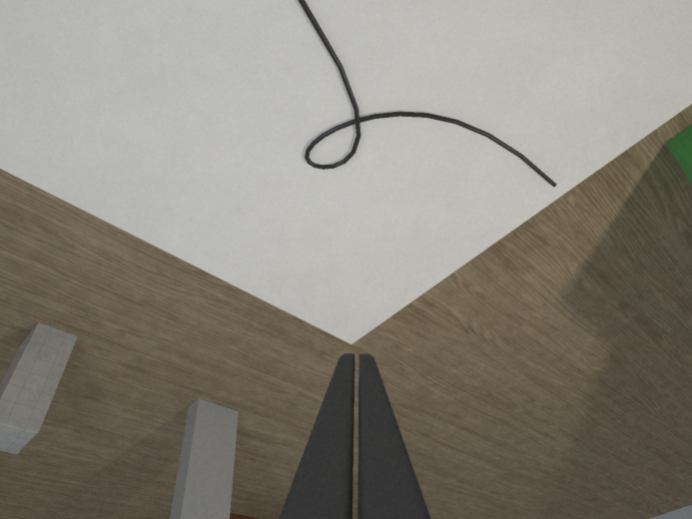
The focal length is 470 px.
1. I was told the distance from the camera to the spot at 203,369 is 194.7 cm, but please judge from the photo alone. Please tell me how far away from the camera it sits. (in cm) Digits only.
164.8
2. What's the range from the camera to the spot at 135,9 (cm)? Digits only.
24
